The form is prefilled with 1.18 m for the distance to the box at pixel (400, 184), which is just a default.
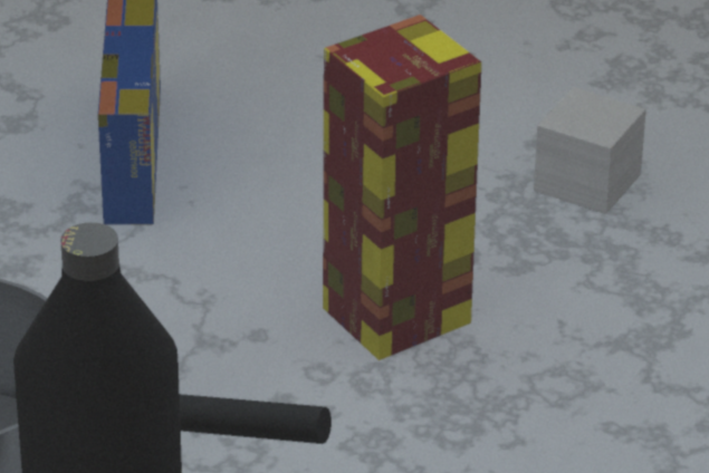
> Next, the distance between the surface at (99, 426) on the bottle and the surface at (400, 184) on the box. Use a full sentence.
Taking depth into account, the surface at (99, 426) on the bottle and the surface at (400, 184) on the box are 0.39 m apart.
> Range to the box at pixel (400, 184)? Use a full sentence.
The distance from the camera to the box at pixel (400, 184) is 1.85 m.
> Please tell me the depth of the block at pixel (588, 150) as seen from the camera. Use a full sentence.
The camera depth at the block at pixel (588, 150) is 2.04 m.
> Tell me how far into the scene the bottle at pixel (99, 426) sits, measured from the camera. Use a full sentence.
Seen from the camera, the bottle at pixel (99, 426) lies at a depth of 1.53 m.
